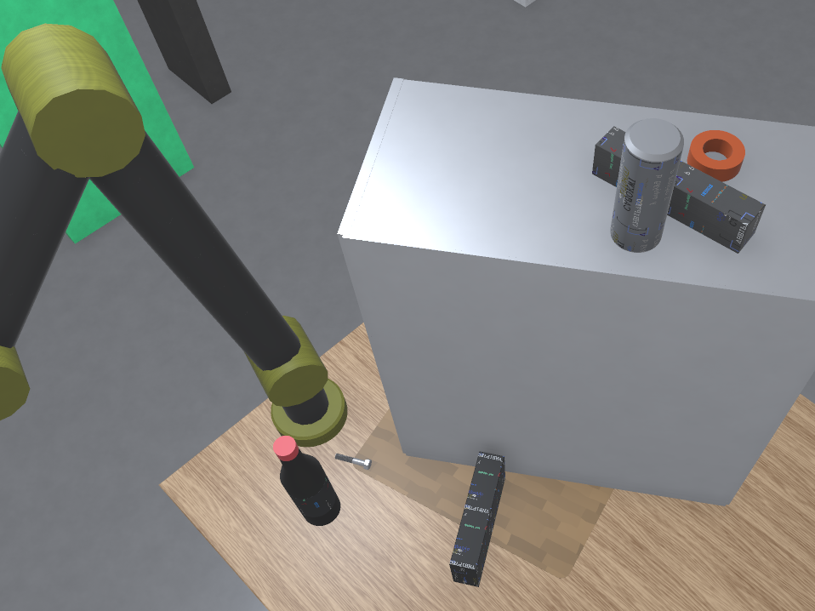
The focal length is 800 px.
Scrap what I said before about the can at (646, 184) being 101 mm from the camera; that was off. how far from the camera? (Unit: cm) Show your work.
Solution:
True size: about 5.2 cm
Opposite edges: (617, 179), (672, 191)
Apparent size = sqrt((672 - 617)^2 + (191 - 179)^2) = 56 px
Depth = focal length * true size / apparent size = 800 * 5.2 / 56 = 74.3 cm
